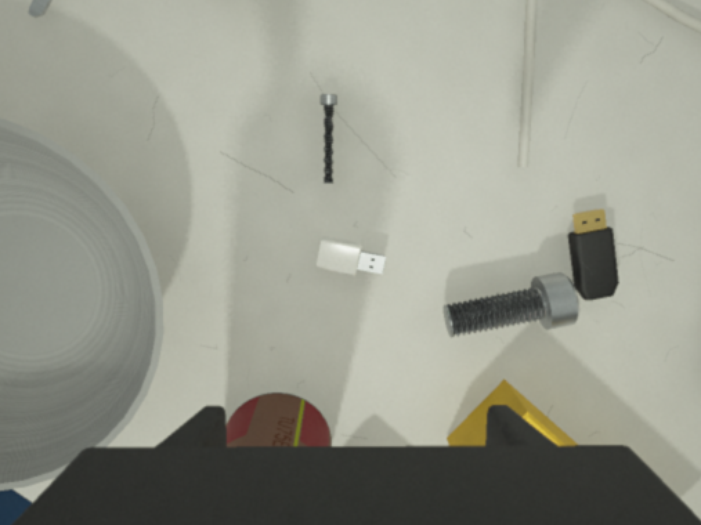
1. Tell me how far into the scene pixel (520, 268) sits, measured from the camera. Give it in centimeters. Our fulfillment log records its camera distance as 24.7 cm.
24.7 cm
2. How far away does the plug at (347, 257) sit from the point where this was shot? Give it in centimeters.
23.3 cm
